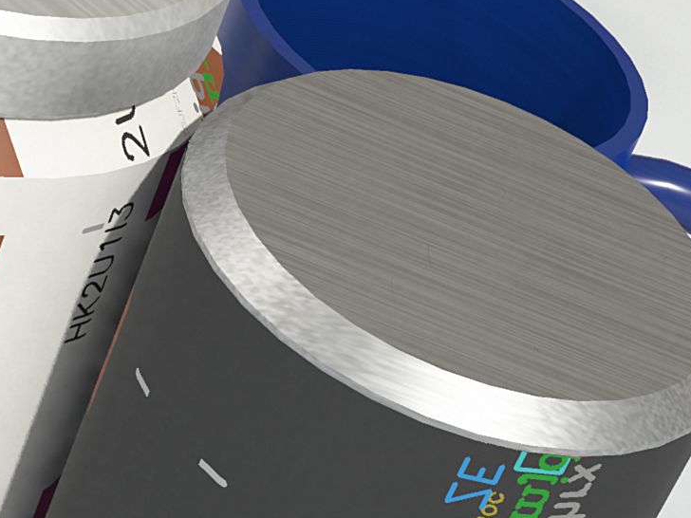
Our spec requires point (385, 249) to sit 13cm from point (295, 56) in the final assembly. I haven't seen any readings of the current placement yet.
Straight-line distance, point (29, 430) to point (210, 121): 5.3cm.
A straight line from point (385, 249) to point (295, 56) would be 8.2cm long.
